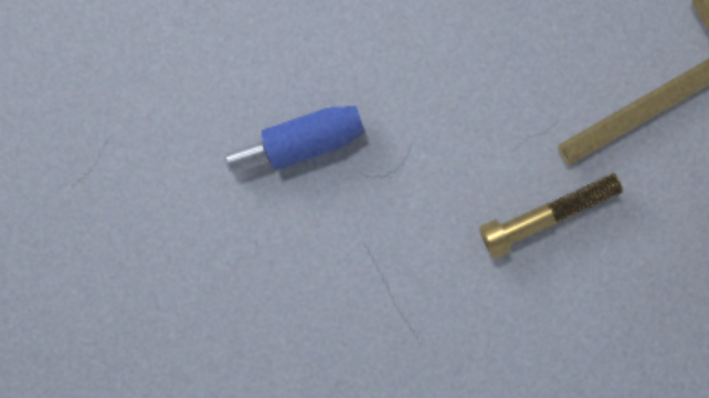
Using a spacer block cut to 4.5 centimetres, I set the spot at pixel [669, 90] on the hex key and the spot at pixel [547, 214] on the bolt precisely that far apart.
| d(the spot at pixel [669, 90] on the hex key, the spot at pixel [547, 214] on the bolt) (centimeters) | 4.5 |
